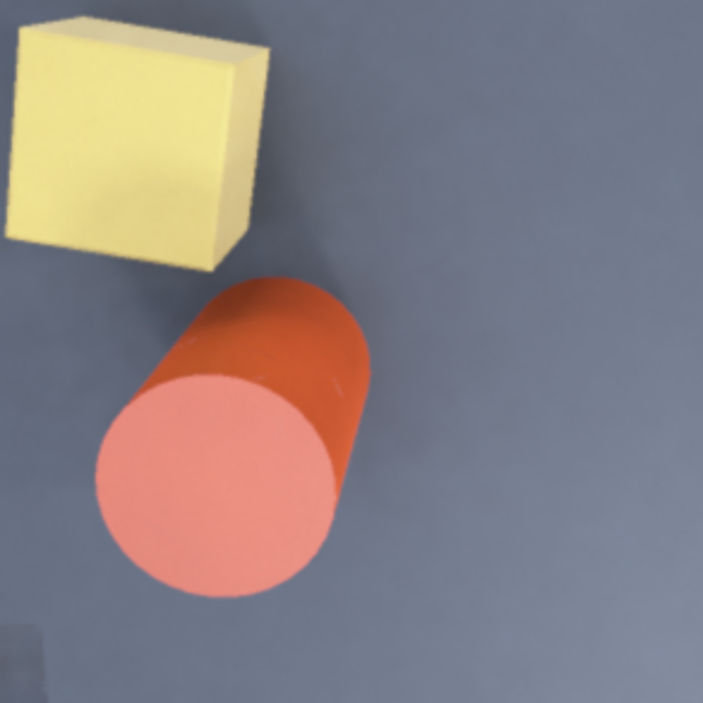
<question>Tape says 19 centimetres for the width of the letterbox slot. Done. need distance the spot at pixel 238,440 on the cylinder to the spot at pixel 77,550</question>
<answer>Around 9.5 centimetres.</answer>
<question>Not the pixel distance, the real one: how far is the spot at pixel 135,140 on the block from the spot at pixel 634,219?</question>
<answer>The distance is about 9.9 centimetres.</answer>
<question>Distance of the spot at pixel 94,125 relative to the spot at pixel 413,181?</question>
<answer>About 6.6 centimetres, straight-line.</answer>
